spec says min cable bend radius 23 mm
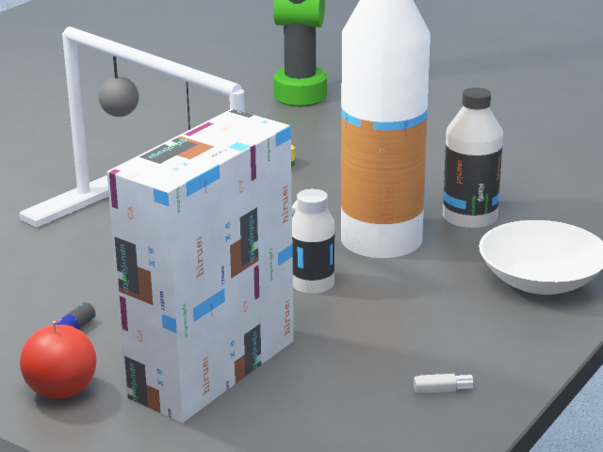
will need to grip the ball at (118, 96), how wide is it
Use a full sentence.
Measured across, the ball at (118, 96) comes to 41 mm.
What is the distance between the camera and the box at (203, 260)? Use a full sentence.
The camera sees the box at (203, 260) at a depth of 1102 mm.
